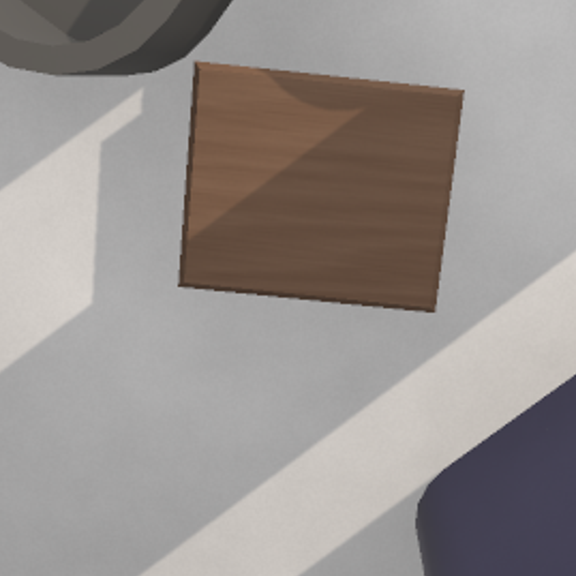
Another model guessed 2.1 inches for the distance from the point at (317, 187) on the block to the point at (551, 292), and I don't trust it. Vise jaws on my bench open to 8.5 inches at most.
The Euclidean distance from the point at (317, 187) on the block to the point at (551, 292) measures 2.5 inches.
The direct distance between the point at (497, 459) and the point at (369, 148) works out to 3 inches.
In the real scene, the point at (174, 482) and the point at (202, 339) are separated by 1.4 inches, point to point.
